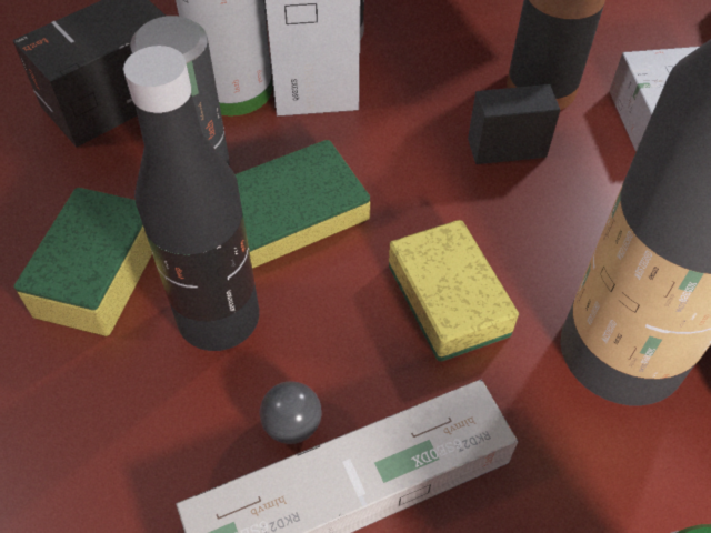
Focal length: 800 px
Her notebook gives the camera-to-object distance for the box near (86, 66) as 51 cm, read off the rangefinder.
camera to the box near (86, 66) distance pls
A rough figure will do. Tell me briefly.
From what you told me, 51 cm.
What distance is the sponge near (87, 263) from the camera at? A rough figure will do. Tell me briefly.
45 cm from the camera.
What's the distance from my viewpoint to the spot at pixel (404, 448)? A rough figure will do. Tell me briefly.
39 cm.
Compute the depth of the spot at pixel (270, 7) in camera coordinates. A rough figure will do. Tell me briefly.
It's 49 cm away.
